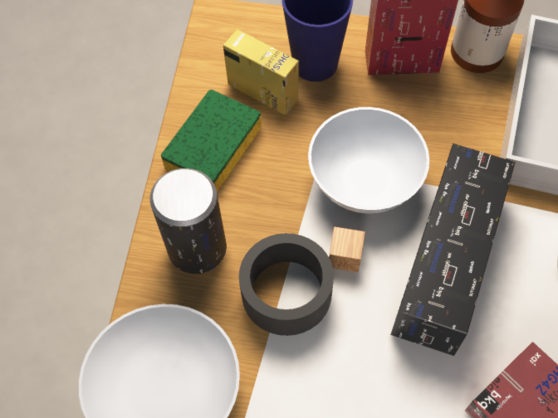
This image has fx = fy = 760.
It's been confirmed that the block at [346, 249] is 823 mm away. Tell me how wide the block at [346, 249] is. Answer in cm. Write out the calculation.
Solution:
Distance = 82.3 cm (given)
Opposite edges: (330, 247), (361, 252)
Span in pixels = sqrt((361 - 330)**2 + (252 - 247)**2) = 31 px
Real span = distance * span in pixels / focal length = 82.3 * 31 / 760 = 3.4 cm
